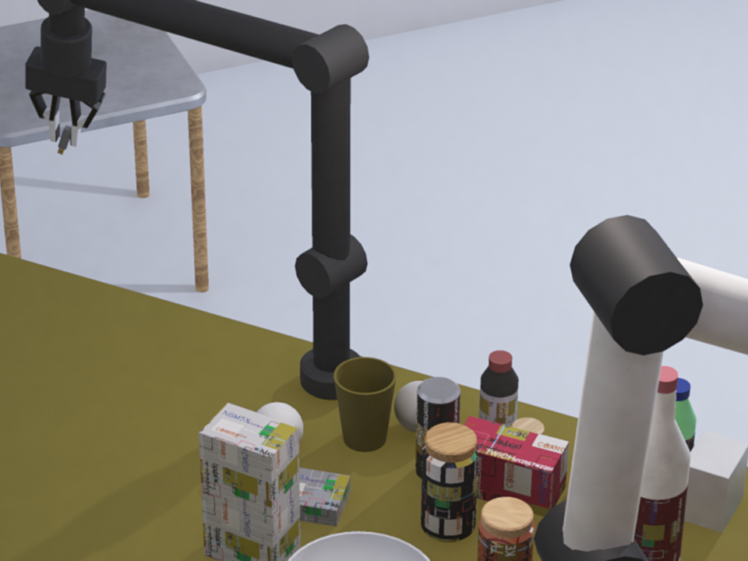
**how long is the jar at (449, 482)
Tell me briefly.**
Around 0.15m, longest side.

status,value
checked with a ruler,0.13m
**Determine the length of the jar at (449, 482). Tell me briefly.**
0.13m end to end.

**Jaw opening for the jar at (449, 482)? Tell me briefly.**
0.06m

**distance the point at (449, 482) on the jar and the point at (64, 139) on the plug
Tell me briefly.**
Straight line: 0.75m.

